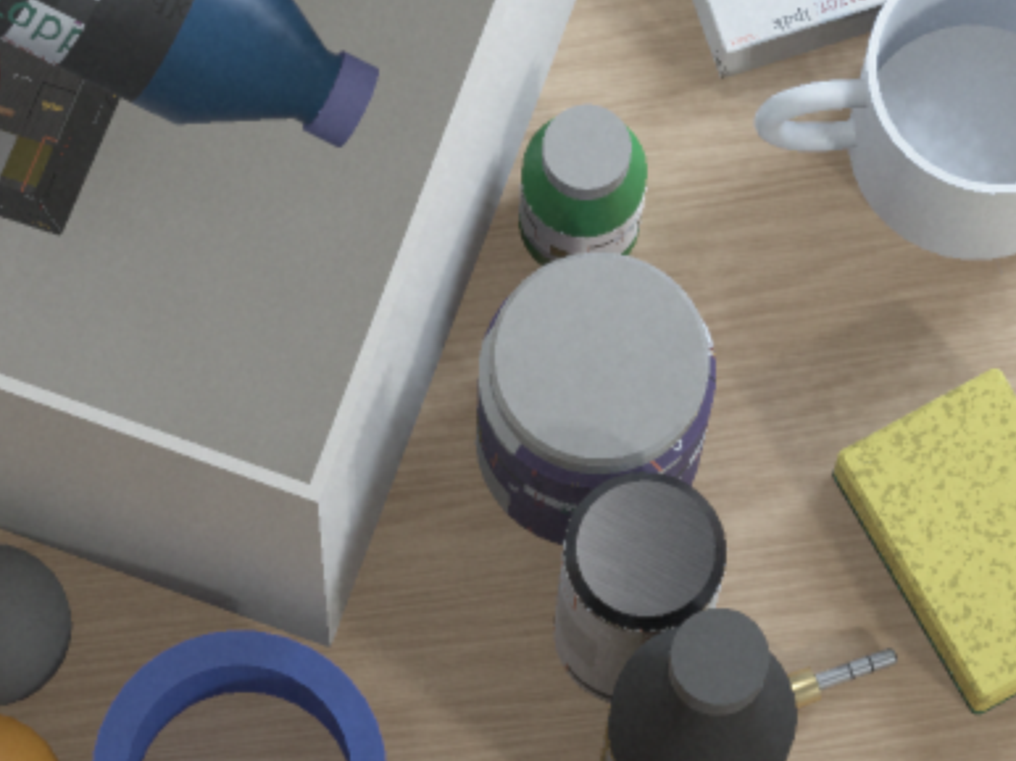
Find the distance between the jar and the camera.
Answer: 1.7 meters
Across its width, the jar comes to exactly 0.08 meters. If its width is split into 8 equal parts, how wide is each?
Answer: 0.01 meters
